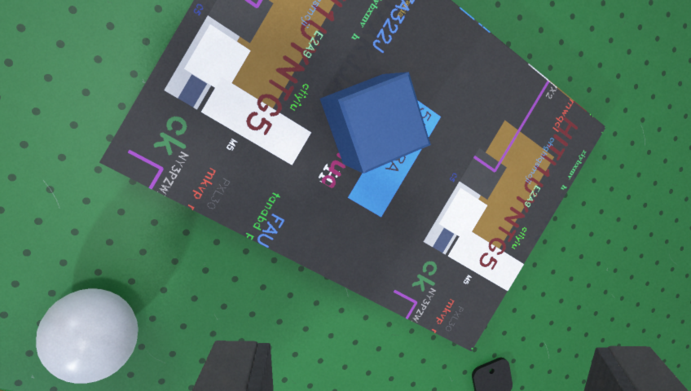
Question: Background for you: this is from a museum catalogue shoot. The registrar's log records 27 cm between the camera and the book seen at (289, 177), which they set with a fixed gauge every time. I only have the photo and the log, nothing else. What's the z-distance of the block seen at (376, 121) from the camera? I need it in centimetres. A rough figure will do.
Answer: 24 cm

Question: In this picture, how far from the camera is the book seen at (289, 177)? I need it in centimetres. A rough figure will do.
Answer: 27 cm

